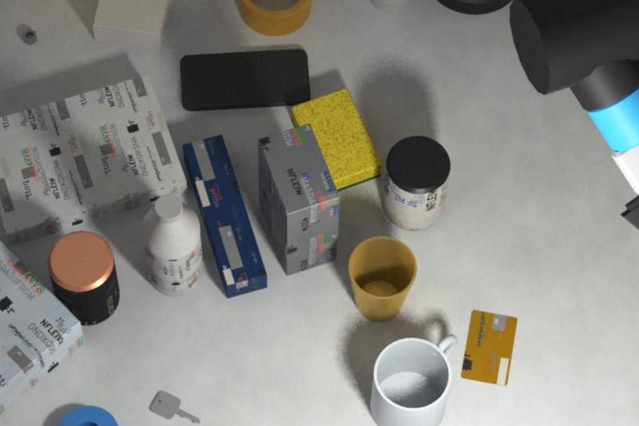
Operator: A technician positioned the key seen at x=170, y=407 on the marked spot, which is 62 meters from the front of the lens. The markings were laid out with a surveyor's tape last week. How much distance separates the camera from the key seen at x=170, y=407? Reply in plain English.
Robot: That 62 meters doesn't fit this picture. I'd estimate 2.43 meters.
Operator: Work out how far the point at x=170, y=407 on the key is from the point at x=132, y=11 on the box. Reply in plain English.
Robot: Around 0.5 meters, point to point.
